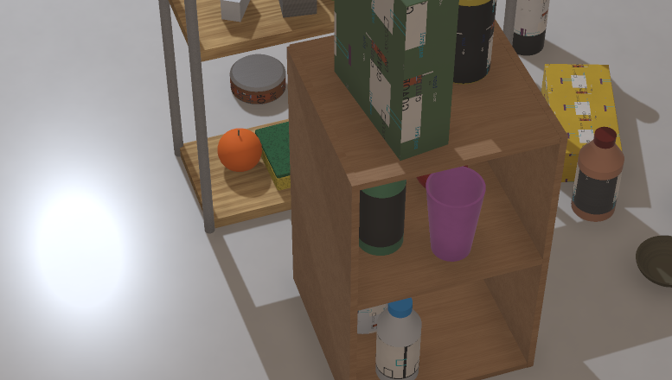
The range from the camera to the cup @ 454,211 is 1.76m.
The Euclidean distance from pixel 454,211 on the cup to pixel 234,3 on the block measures 0.41m.
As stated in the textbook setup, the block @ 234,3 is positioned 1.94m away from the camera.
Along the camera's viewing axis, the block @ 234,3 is 1.94m out.
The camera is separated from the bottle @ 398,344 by 1.89m.
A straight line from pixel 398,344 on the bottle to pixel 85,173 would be 0.6m long.
